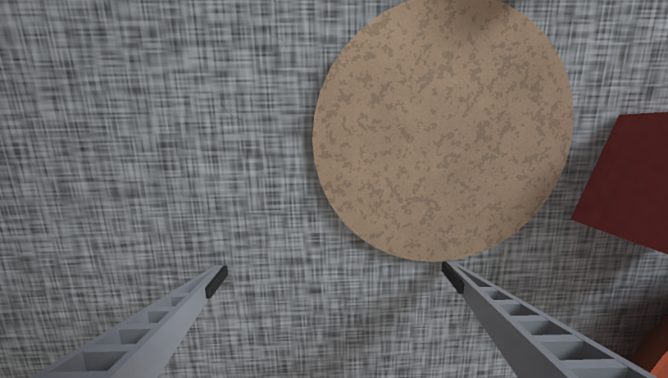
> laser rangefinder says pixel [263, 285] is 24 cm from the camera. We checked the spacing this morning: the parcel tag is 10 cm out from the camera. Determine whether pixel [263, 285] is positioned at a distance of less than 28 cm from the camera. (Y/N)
Y
